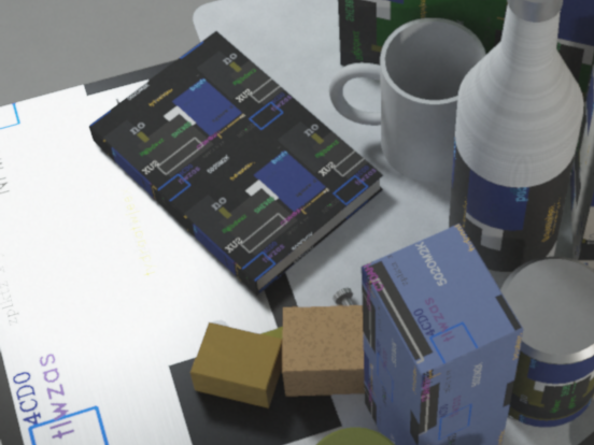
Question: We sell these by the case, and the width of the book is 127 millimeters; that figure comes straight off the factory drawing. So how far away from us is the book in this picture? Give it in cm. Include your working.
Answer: Physical span = 12.7 cm (your figure)
Edges: (177, 219), (292, 97)
Span in pixels = √((292 - 177)² + (219 - 97)²) = 168 px
Focal length ≈ 1500 px
Depth = focal length × physical span / span in pixels = 1500 × 12.7 / 168 = 113.4 cm
